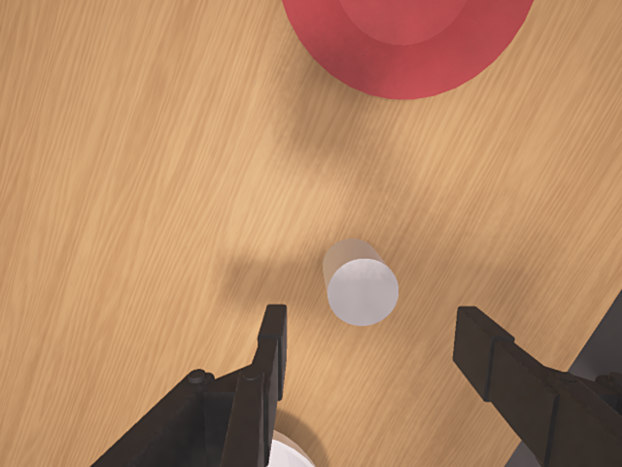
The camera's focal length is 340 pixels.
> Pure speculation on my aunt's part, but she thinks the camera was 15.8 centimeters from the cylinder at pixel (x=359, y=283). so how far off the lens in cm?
18.5 centimeters
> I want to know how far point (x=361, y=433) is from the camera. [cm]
26.1 centimeters
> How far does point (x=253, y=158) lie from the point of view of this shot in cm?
21.7 centimeters
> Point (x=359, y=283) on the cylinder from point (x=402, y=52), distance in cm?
13.6 centimeters
